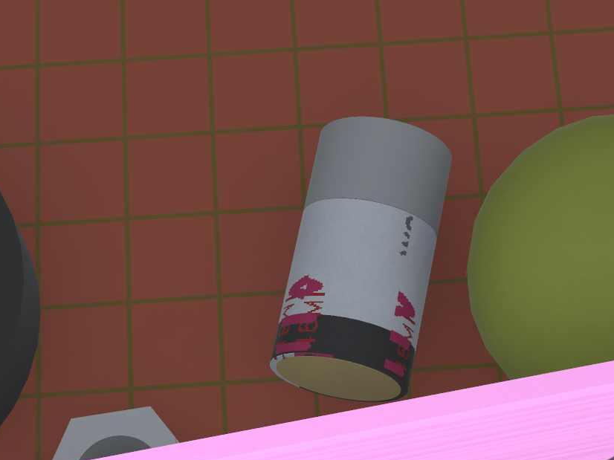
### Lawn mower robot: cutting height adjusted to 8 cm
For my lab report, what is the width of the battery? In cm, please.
3

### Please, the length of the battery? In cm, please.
7

